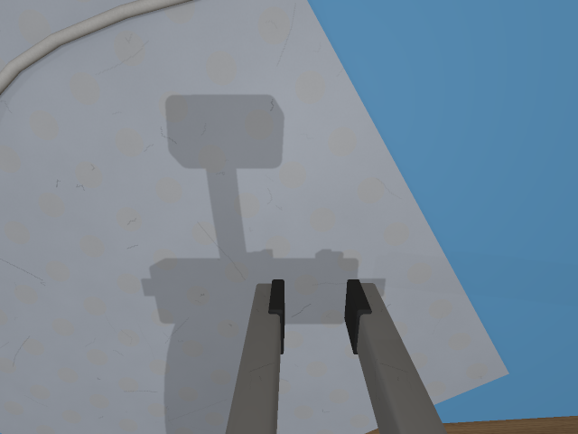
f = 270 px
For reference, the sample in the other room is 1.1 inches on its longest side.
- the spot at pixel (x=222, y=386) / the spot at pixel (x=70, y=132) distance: 7.3 inches
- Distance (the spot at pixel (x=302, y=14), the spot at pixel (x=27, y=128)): 5.8 inches
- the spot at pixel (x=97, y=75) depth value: 5.1 inches
